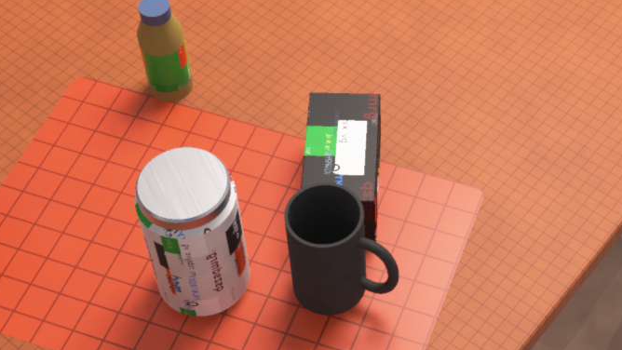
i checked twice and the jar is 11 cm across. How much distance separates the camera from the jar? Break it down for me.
Physical size: about 11.0 cm (given)
Endpoints: (146, 245), (240, 217)
Apparent size = sqrt((240 - 146)^2 + (245 - 217)^2) = 98 px
Focal length: about 1240 px
Distance from the camera = focal length * physical size / apparent size = 1240 * 11.0 / 98 = 139.2 cm
